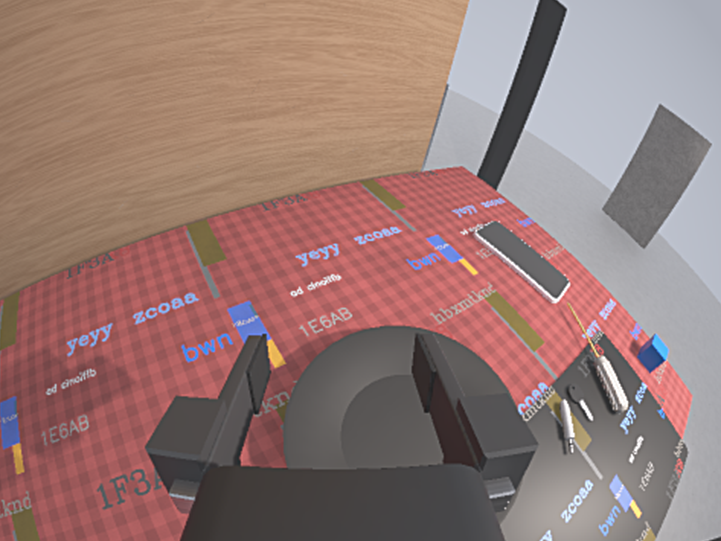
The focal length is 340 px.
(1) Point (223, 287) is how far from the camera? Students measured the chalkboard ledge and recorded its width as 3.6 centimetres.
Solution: 30 centimetres.
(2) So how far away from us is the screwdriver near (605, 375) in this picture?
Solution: 29 centimetres.
